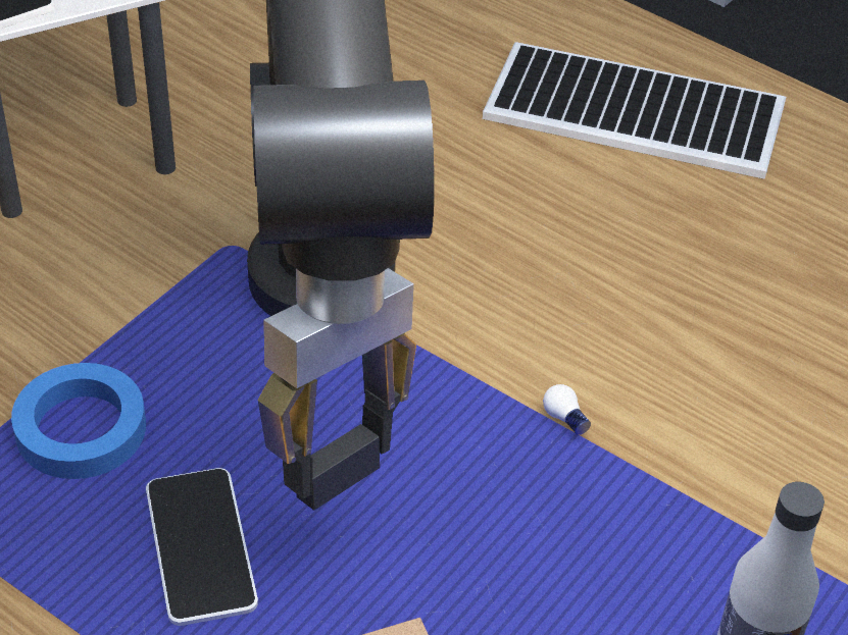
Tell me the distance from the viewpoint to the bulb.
~1.47 m.

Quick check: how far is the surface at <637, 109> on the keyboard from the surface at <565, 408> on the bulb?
~0.44 m.

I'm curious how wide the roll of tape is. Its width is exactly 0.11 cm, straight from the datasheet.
I think there's been a mix-up: it looks like 0.11 m, not 0.11 cm.

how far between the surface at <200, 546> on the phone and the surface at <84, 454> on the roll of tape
~0.14 m.

